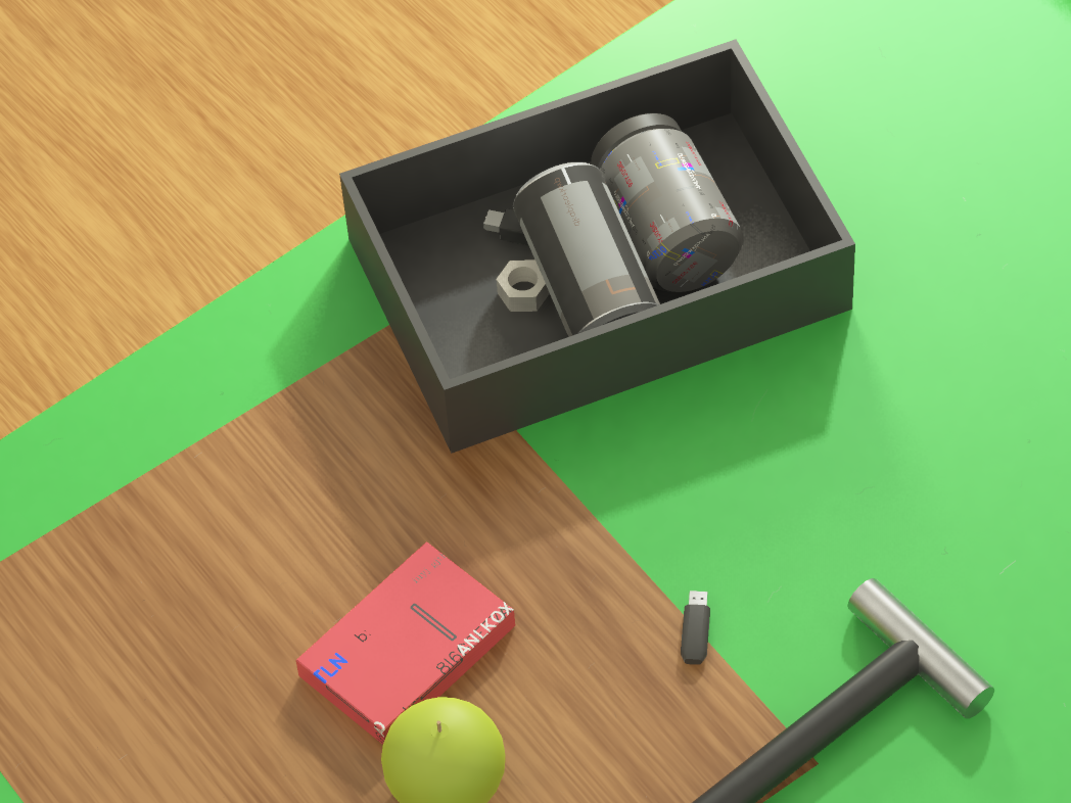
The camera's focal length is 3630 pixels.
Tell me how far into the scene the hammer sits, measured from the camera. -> ~2.32 m
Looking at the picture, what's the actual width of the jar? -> ~0.07 m
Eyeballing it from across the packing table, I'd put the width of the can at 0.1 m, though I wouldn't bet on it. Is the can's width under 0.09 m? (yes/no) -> yes
